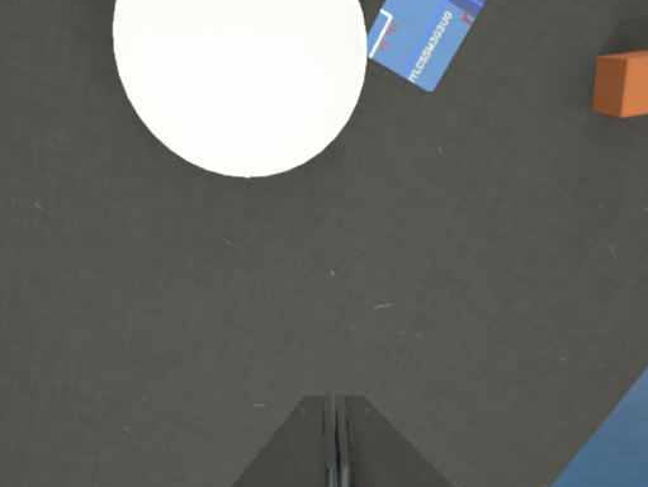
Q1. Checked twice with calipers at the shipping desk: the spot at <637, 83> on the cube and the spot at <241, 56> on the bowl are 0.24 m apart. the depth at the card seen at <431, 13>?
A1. 0.31 m.

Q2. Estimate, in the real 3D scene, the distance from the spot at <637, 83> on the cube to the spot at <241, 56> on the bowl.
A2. From what you told me, 0.24 m.

